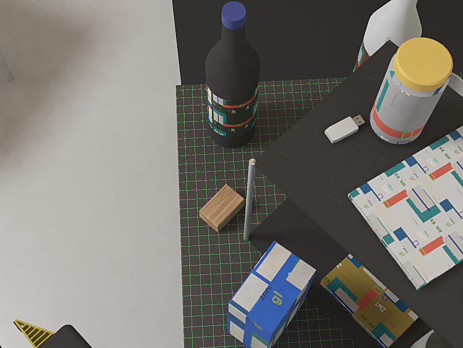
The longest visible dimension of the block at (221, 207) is 6.5 cm.
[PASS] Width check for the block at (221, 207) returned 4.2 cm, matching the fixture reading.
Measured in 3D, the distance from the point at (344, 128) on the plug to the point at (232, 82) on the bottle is 19.3 cm.
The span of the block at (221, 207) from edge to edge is 4.2 cm.
